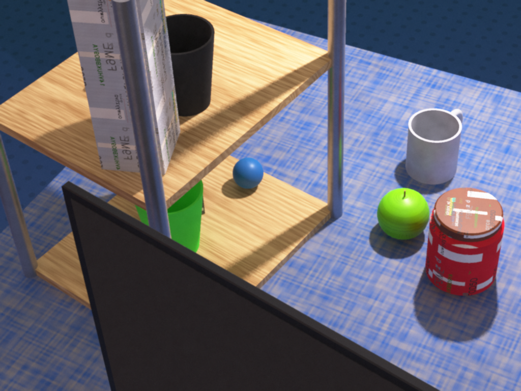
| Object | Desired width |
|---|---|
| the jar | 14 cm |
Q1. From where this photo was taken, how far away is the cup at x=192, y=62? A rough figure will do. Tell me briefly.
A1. 109 cm or so.

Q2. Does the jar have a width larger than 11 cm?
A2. no

